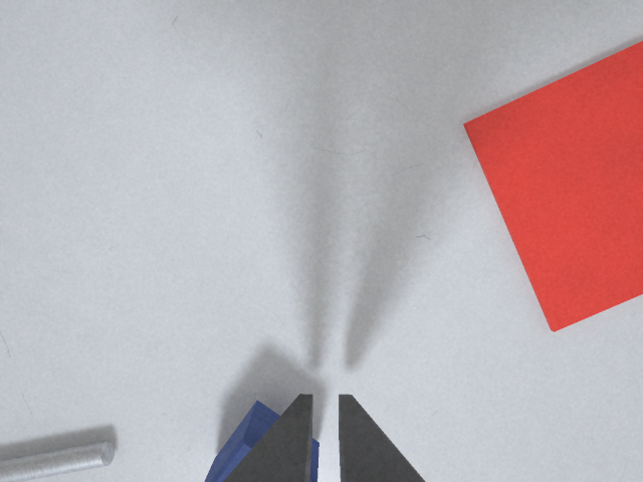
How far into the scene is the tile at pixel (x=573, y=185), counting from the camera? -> about 149 millimetres
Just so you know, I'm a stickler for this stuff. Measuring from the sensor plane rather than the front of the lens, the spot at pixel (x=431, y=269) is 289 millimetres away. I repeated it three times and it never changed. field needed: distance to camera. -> 289 millimetres
